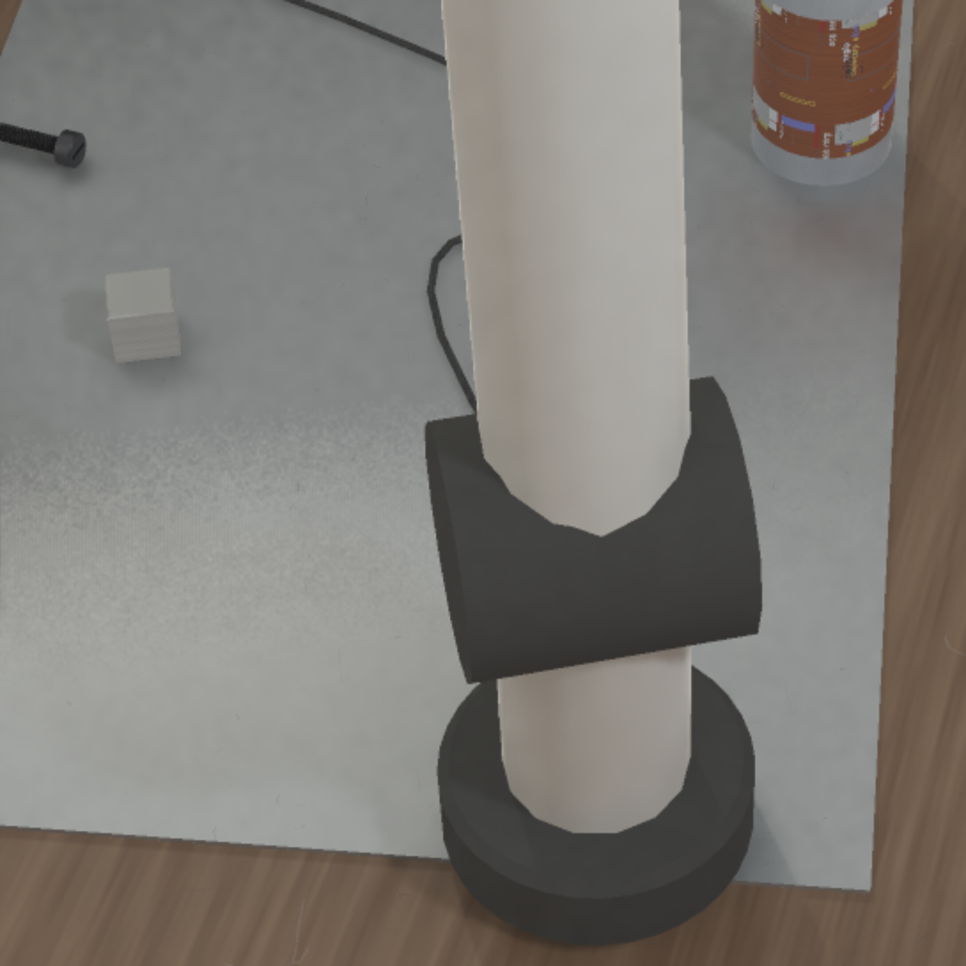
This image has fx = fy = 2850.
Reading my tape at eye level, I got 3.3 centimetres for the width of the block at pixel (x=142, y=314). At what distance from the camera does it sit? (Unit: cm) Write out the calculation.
Real span ≈ 3.3 cm (from the question)
Opposite edges: (109, 319), (176, 310)
Span in pixels = √((176 - 109)² + (319 - 310)²) = 68 px
Distance = focal length · real span / span in pixels = 2850 · 3.3 / 68 = 138.3 cm
